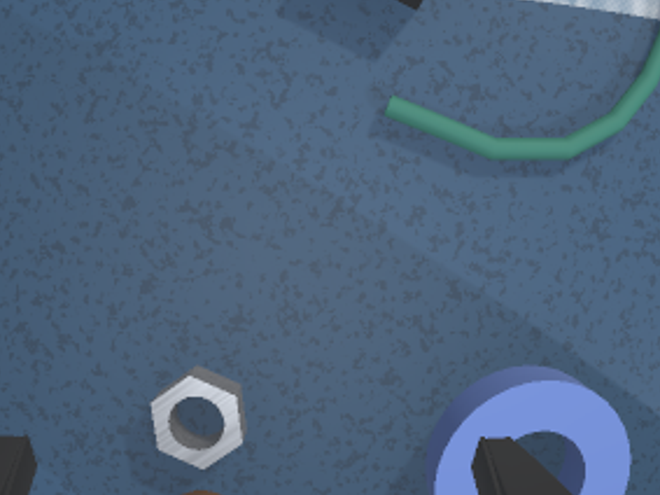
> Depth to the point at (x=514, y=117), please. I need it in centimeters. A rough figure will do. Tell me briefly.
The point at (x=514, y=117) is at a depth of 21 centimetres.
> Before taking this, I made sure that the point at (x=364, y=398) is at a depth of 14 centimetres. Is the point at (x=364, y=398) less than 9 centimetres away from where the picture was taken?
No.
